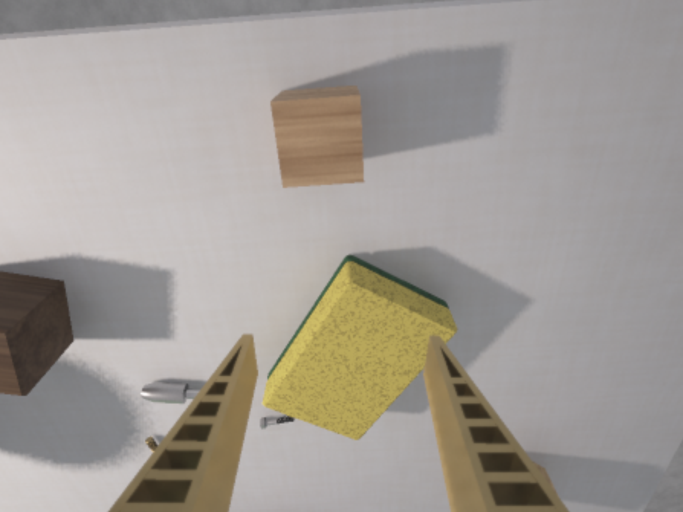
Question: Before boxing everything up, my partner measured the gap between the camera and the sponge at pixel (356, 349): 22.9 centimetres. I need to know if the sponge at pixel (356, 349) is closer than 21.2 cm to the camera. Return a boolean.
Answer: false

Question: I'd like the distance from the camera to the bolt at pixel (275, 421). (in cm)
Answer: 29.2 cm

